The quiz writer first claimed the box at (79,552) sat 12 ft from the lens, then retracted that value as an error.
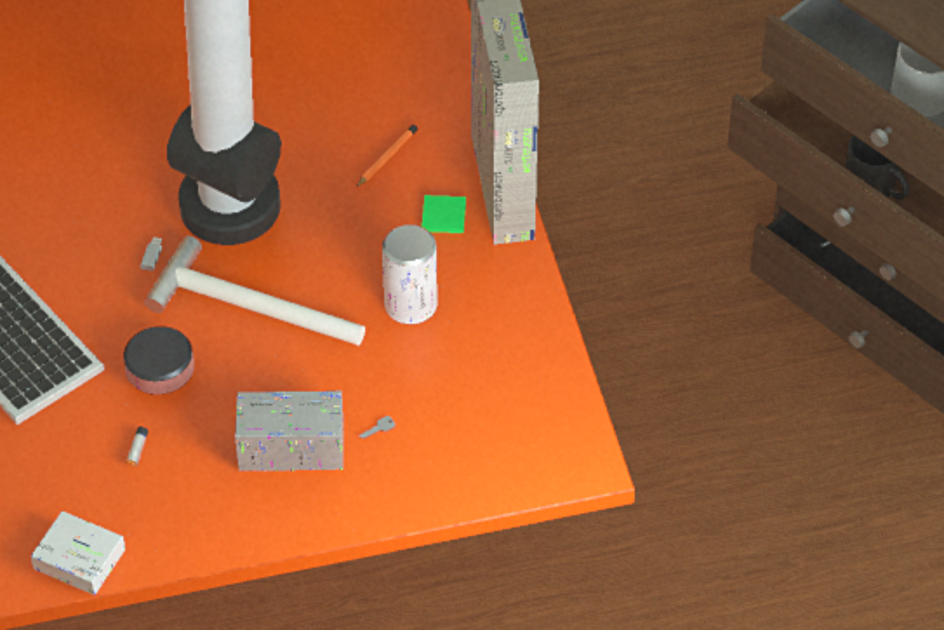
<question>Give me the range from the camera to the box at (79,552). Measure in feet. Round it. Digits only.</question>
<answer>10</answer>
